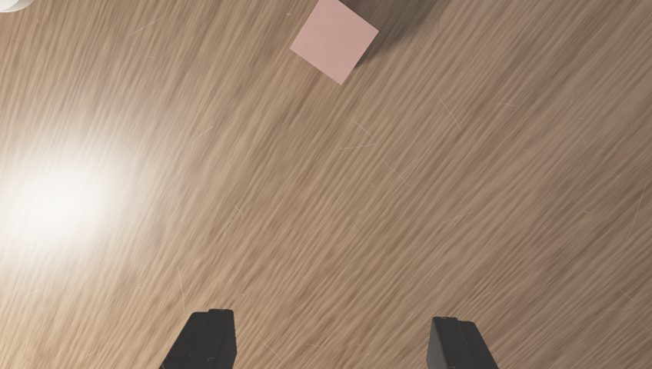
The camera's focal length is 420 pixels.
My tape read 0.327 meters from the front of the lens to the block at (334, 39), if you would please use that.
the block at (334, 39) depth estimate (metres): 0.327
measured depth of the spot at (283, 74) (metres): 0.389
